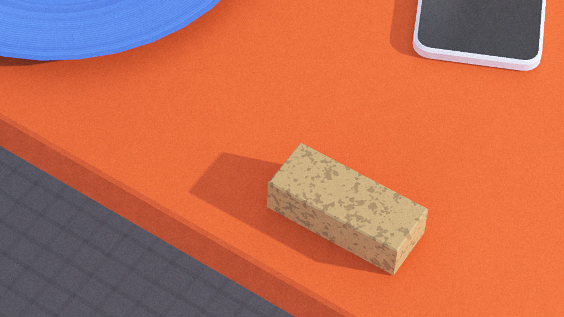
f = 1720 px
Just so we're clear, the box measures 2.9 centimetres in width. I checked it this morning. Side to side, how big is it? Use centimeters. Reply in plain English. Measured across, the box comes to 2.9 centimetres.
